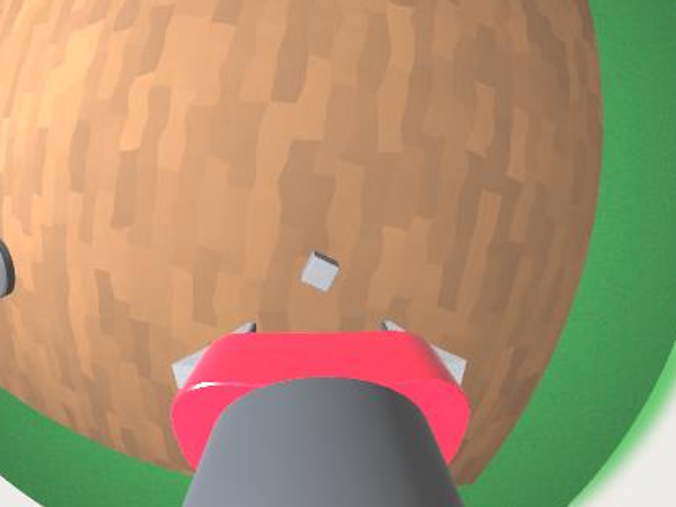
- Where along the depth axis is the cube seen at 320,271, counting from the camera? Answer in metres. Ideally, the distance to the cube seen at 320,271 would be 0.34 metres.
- 0.256 metres
